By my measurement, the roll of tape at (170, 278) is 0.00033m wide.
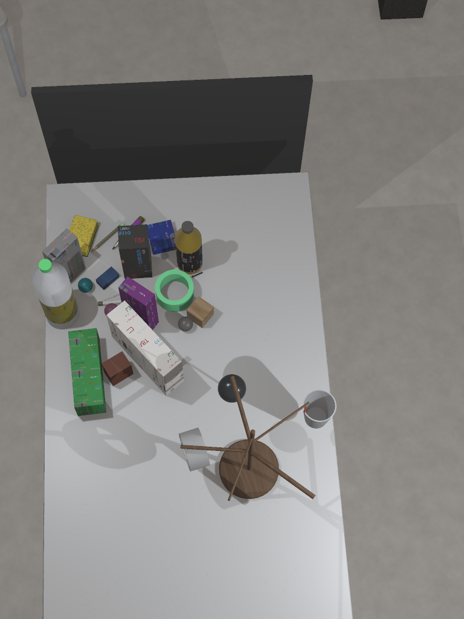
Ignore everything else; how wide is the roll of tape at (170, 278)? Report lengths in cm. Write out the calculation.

0.00033m can't be right, so I'll go by the picture.
Distance ≈ 278.7 cm
Edges: (155, 290), (193, 290)
Size in pixels = 193 − 155 = 38 px
Focal length ≈ 1060 px
Physical size = distance × size in pixels / focal length = 278.7 × 38 / 1060 = 10.0 cm
